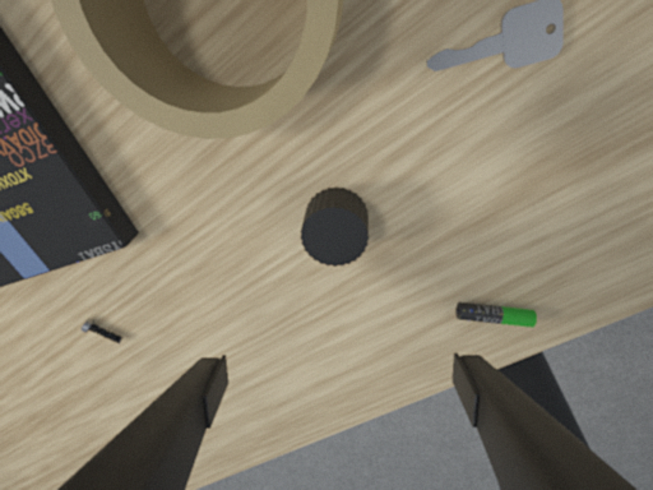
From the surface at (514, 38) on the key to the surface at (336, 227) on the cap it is 11 cm.
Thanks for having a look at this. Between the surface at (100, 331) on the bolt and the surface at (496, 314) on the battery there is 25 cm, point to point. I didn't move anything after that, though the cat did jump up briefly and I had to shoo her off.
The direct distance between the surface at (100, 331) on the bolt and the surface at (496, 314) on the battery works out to 25 cm.
